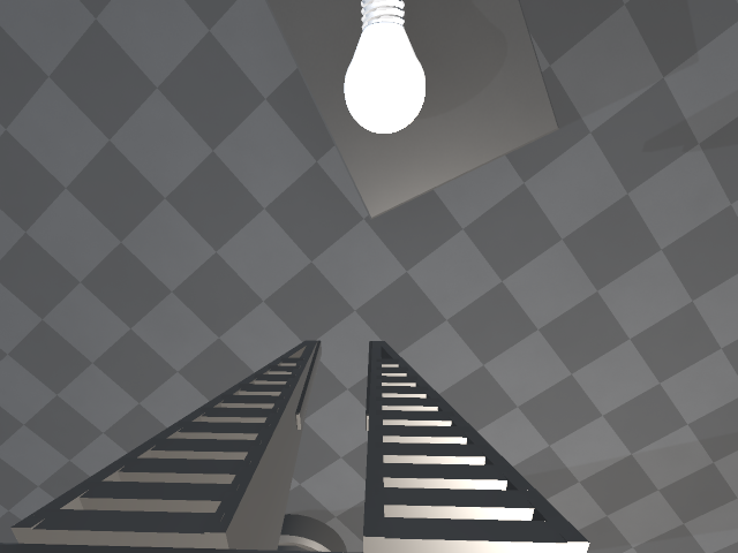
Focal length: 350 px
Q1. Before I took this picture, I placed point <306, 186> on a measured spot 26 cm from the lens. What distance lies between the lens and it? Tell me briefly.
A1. Based on your figure, 26 cm.

